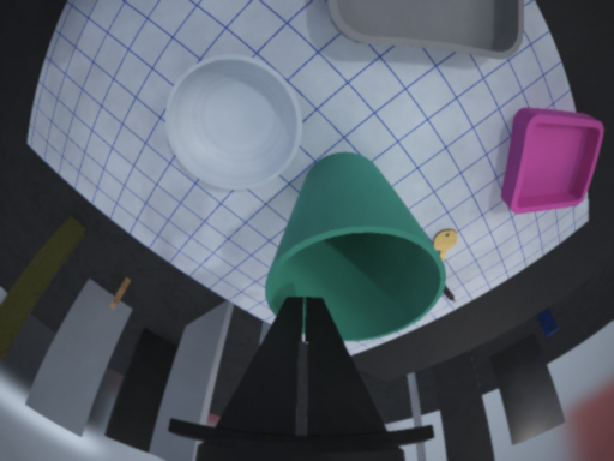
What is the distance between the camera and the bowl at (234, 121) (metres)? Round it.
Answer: About 0.18m from the camera.
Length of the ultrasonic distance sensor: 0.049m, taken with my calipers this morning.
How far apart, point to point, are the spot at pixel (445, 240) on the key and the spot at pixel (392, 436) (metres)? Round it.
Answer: Approximately 0.2m.
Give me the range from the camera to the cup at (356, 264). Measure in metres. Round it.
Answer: About 0.19m from the camera.
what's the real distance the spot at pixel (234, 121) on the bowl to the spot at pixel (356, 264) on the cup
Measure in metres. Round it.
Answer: Approximately 0.13m.
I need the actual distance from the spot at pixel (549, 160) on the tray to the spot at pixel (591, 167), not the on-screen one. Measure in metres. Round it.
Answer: 0.06m or so.
